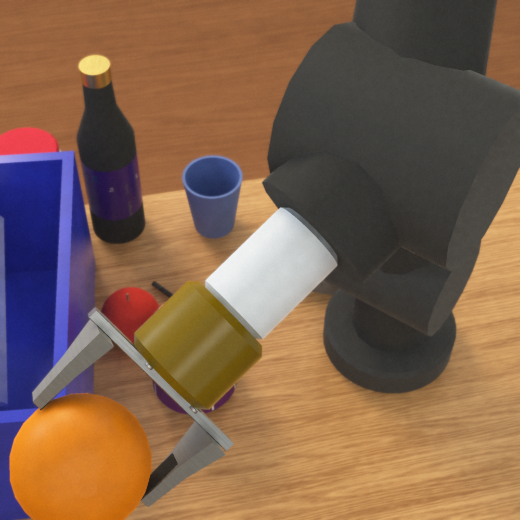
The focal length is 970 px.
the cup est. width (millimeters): 60
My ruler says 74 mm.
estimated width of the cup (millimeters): 74
